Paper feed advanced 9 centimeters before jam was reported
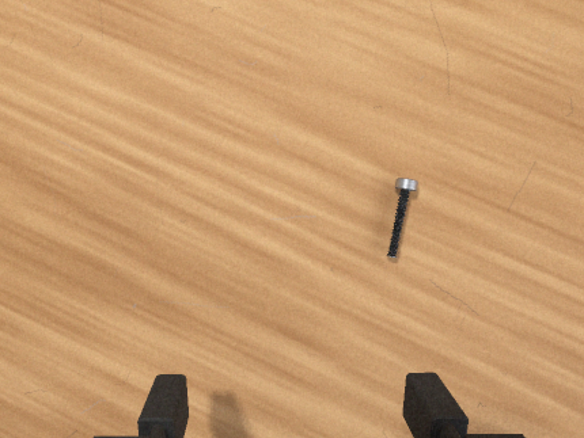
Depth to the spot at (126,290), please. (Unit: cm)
16
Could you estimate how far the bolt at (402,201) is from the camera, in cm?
16
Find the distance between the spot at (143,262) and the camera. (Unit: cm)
16
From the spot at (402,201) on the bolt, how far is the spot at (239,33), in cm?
9
